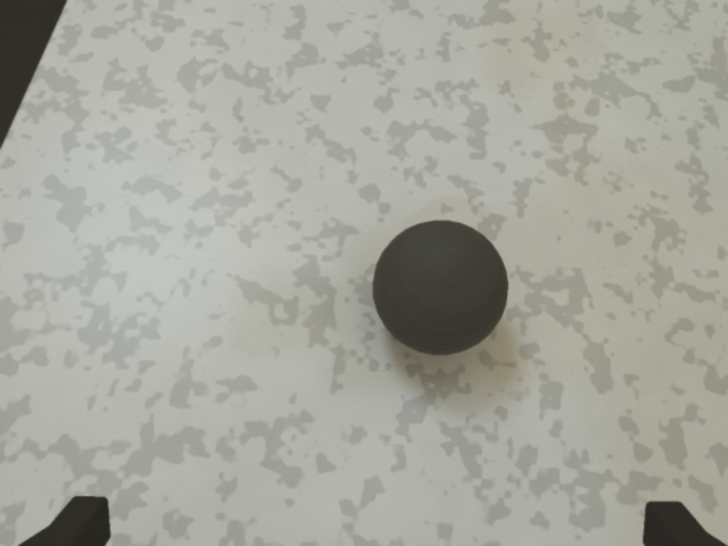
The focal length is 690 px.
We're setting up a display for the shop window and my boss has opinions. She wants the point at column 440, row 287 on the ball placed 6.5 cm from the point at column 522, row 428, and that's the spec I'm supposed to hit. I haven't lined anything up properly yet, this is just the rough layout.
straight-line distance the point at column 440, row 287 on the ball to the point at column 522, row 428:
5.6 cm
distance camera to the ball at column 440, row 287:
18.5 cm
